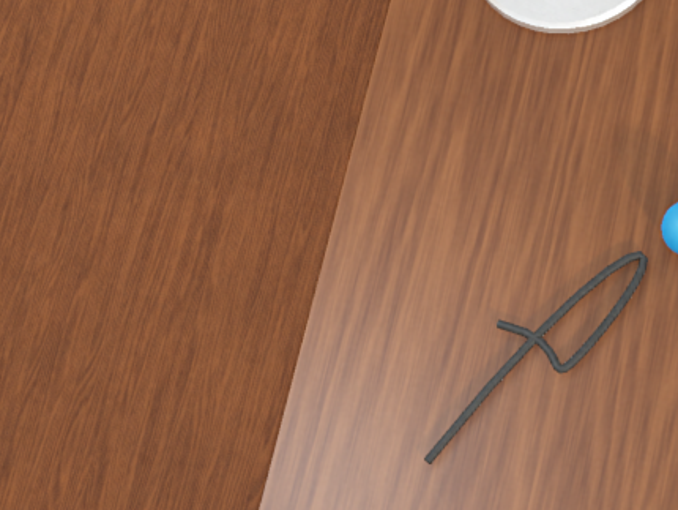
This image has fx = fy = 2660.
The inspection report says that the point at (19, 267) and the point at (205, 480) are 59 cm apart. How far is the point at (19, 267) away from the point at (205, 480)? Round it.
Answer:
59 cm.
